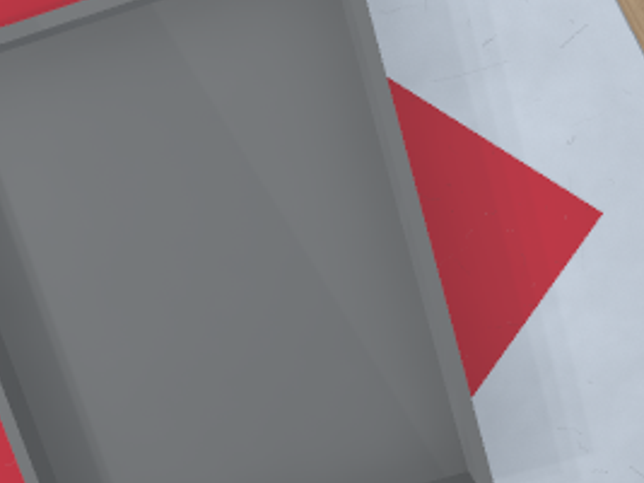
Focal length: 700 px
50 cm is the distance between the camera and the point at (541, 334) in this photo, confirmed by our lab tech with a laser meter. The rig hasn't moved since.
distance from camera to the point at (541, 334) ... 50 cm
